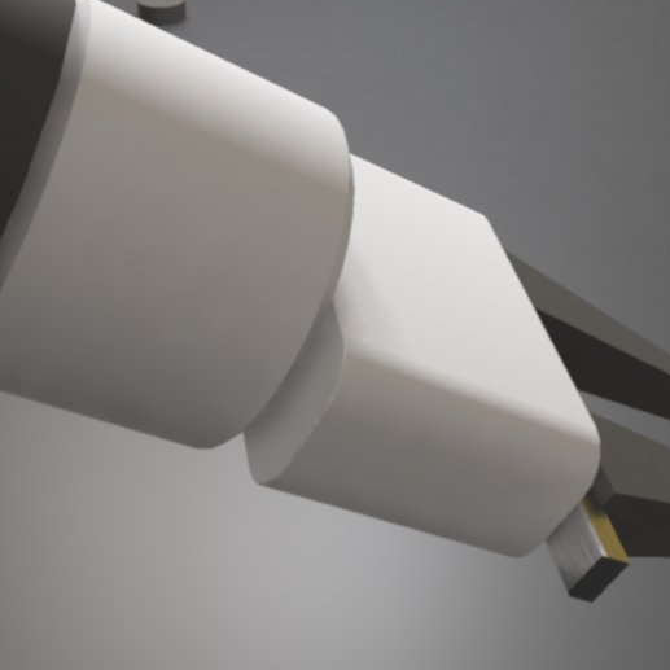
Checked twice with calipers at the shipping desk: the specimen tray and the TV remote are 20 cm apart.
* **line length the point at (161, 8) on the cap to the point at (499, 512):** 61 cm.
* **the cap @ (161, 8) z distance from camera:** 73 cm.
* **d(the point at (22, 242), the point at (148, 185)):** 2 cm.
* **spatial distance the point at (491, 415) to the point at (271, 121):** 6 cm.
